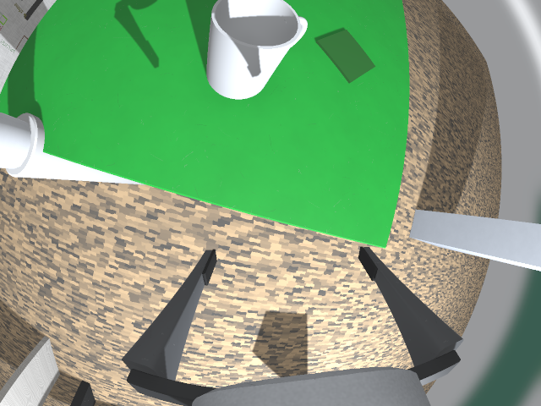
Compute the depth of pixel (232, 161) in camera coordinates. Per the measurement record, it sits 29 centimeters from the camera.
Pixel (232, 161) sits 29 centimeters from the camera.
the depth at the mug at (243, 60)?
Relative to the camera, the mug at (243, 60) sits at a depth of 18 centimeters.
